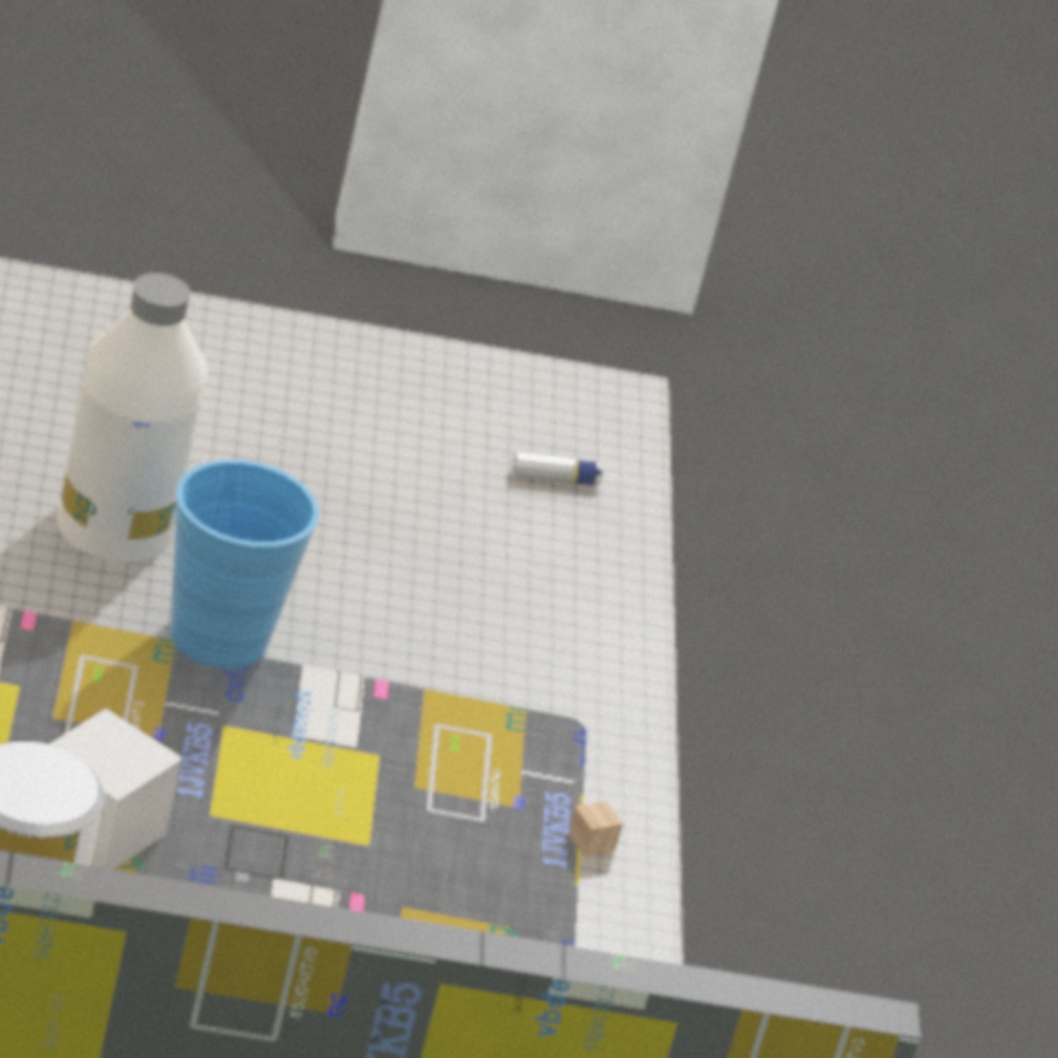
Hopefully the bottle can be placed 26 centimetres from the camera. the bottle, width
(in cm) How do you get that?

Depth: about 255.4 cm
Endpoints: (77, 405), (194, 428)
Span in the image = sqrt((194 - 77)^2 + (428 - 405)^2) = 119 px
Focal length: about 4840 px
True span = depth * span in the image / focal length = 255.4 * 119 / 4840 = 6.3 cm
